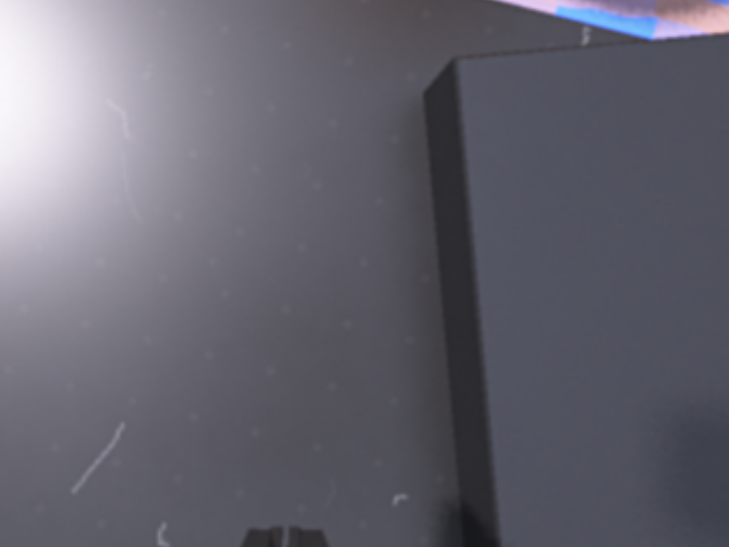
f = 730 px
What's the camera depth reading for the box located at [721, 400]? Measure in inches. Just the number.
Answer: 7
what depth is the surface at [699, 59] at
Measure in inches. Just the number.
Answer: 7
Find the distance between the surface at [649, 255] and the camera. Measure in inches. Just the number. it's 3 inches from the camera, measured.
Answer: 3
